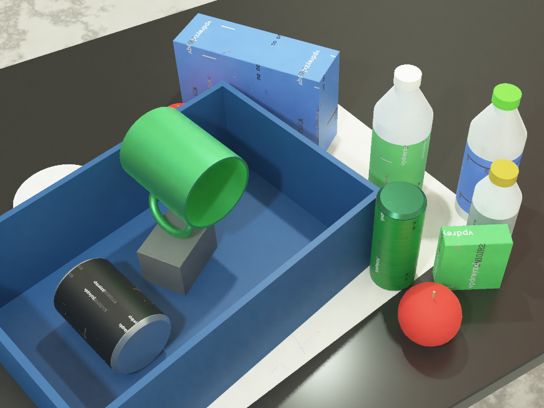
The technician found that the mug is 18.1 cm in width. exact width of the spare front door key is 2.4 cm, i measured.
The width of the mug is 18.1 cm.
